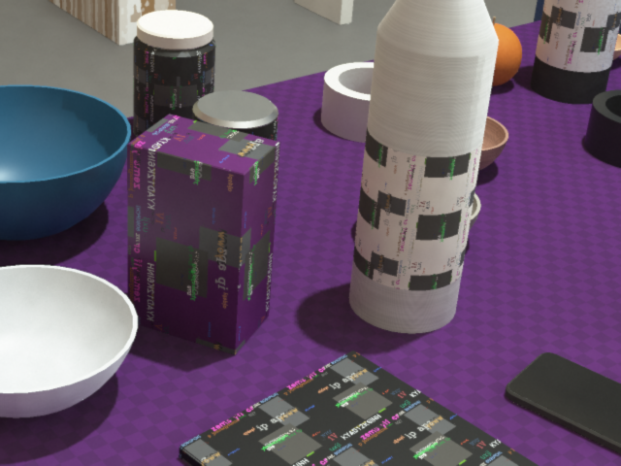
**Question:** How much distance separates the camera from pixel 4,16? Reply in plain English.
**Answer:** Approximately 155.5 inches.

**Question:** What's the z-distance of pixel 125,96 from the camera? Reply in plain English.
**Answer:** Maybe 136.3 inches.

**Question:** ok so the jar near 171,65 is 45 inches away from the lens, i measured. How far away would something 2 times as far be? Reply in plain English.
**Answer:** That comes to 90 inches.

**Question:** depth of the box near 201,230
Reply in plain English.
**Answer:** The depth is 33.9 inches.

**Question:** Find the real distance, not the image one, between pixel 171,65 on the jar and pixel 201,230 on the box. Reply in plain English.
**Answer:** It comes to 12.9 inches.

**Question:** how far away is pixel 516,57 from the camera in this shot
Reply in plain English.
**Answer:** 54 inches from the camera.

